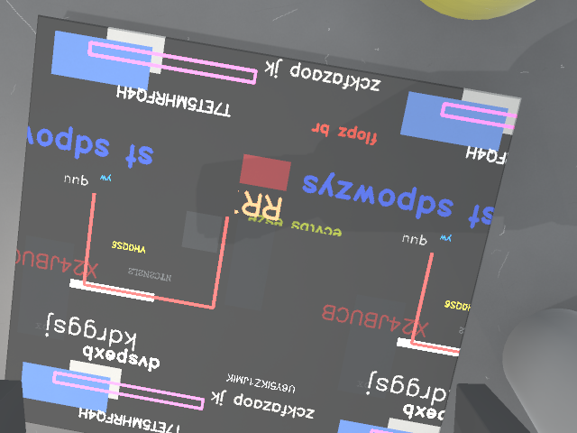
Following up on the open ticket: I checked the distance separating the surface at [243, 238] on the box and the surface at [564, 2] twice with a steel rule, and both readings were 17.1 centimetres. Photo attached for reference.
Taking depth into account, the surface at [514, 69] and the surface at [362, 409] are 16.5 centimetres apart.
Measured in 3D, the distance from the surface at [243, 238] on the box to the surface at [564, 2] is 17.1 centimetres.
